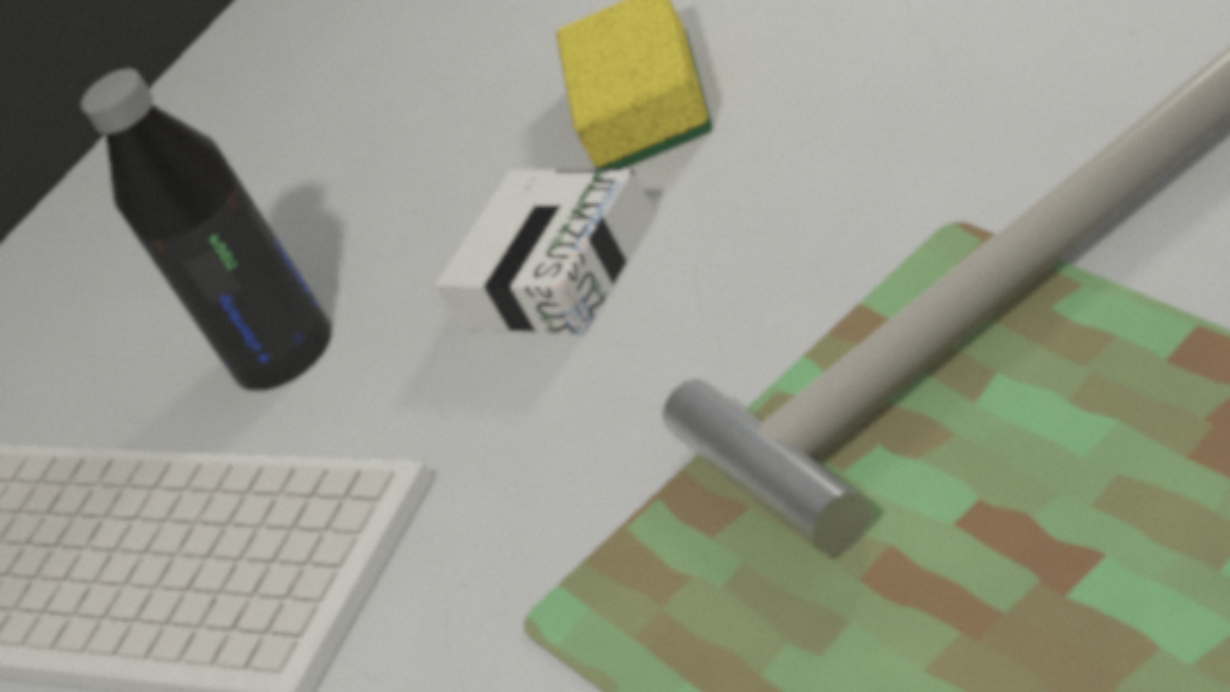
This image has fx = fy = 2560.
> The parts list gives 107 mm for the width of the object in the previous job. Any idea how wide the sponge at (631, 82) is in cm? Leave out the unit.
6.4
